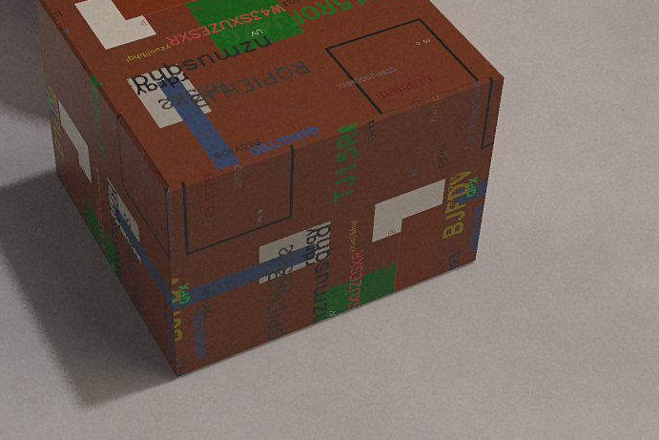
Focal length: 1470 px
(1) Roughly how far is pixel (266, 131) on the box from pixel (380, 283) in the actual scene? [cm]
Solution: Taking depth into account, pixel (266, 131) on the box and pixel (380, 283) are 6.2 centimetres apart.
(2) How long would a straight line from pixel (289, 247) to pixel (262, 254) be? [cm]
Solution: The vector from pixel (289, 247) to pixel (262, 254) has a length of 0.7 centimetres.
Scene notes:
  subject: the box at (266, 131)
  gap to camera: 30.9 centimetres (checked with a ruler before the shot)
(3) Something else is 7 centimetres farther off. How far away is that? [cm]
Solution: That comes to 37.9 centimetres.
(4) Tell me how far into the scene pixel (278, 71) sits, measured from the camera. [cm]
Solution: Pixel (278, 71) has a depth from the camera of 32.3 centimetres.
